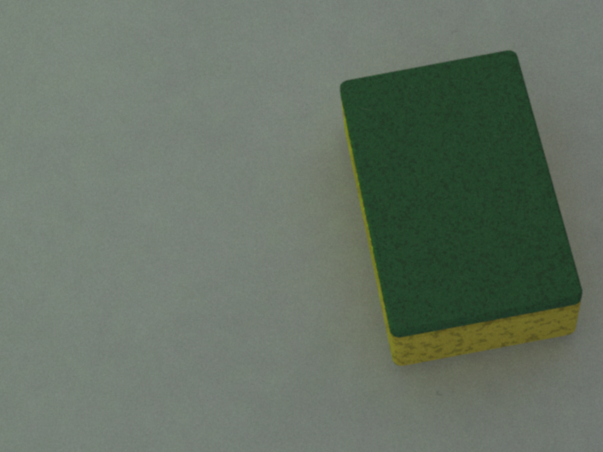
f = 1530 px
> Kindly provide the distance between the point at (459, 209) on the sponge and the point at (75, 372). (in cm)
About 14.8 centimeters.
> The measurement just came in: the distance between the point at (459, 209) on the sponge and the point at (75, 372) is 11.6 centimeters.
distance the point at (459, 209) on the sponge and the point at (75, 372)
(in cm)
11.6 centimeters.
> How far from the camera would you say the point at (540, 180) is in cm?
About 41.4 centimeters.
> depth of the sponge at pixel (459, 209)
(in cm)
About 41.2 centimeters.
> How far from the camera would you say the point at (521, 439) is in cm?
About 40.9 centimeters.
